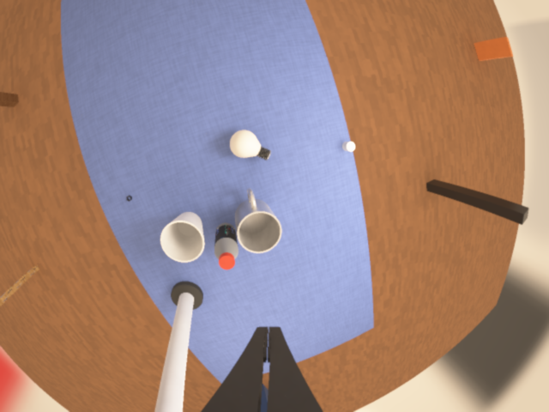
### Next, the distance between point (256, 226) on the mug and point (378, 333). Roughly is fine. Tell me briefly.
Just about 238 cm.

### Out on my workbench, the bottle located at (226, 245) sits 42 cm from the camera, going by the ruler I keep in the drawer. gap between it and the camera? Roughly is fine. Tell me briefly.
The depth is 42 cm.

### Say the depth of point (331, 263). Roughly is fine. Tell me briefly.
62 cm from the camera.

